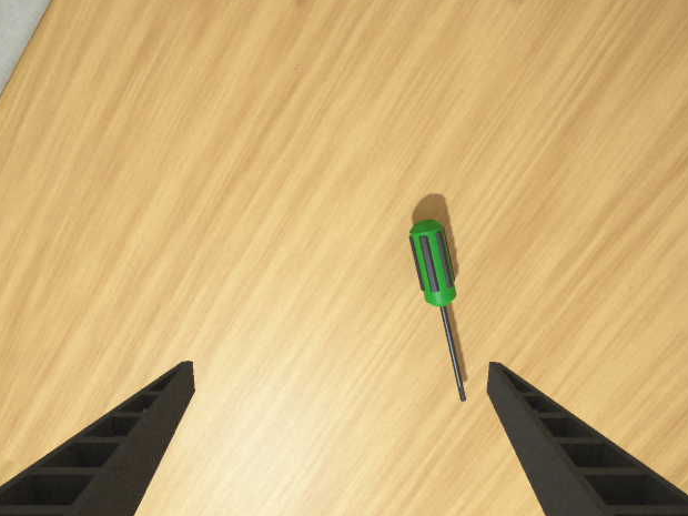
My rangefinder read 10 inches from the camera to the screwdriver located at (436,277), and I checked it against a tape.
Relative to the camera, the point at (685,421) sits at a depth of 12 inches.
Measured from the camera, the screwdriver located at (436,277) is 10 inches away.
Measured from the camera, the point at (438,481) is 12 inches away.
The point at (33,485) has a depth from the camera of 4 inches.
